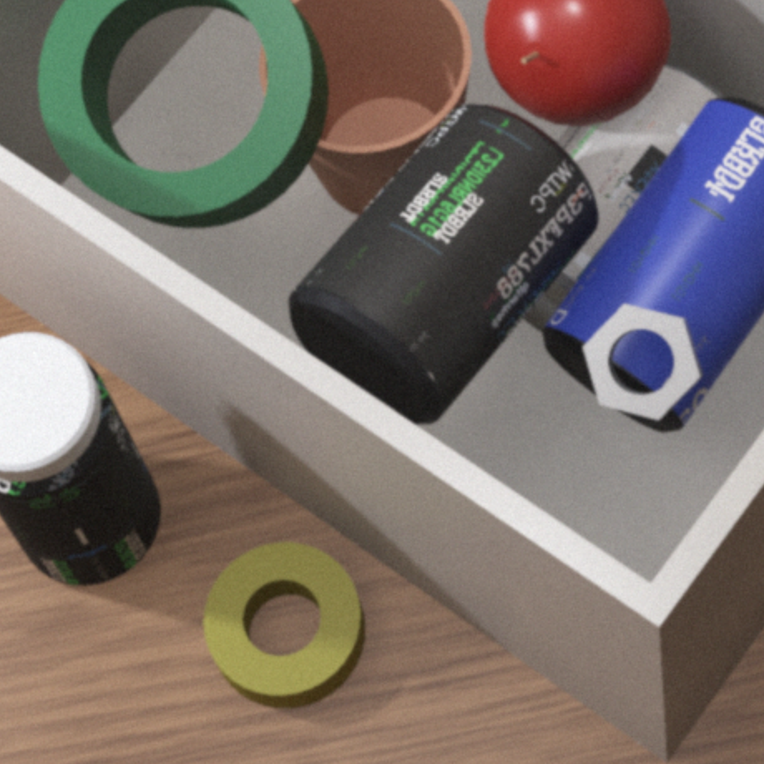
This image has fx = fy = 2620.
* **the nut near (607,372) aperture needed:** 4.4 cm
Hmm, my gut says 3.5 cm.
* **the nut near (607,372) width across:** 4.4 cm
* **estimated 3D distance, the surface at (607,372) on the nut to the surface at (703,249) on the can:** 6.6 cm
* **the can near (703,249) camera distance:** 100 cm
